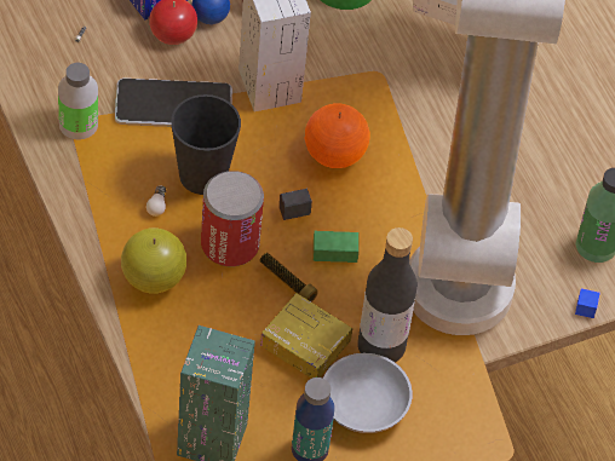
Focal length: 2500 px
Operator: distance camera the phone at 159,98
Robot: 3.3m.
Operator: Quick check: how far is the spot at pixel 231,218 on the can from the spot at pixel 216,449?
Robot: Looks like 0.3m.
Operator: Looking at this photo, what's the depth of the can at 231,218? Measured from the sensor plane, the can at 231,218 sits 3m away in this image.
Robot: The camera is 3m from the can at 231,218.
